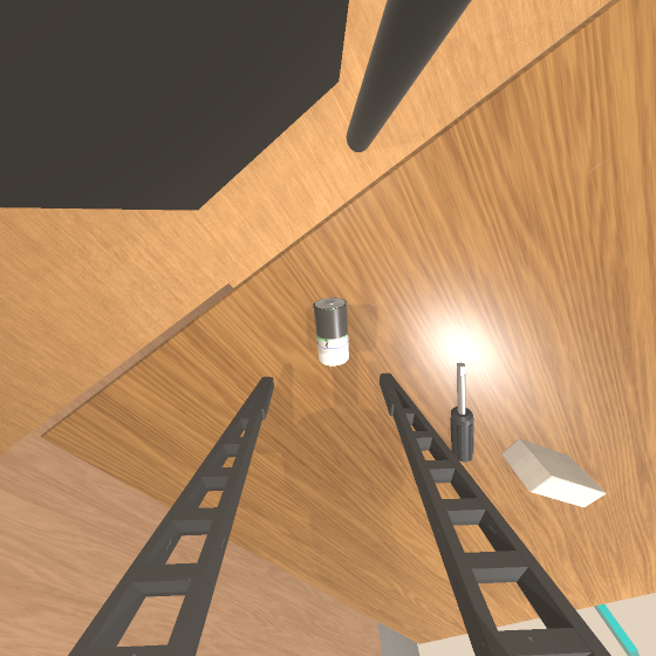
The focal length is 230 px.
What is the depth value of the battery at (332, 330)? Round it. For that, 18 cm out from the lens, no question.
18 cm.
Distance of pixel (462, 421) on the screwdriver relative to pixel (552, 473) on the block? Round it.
11 cm.
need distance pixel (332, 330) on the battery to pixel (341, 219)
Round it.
8 cm.
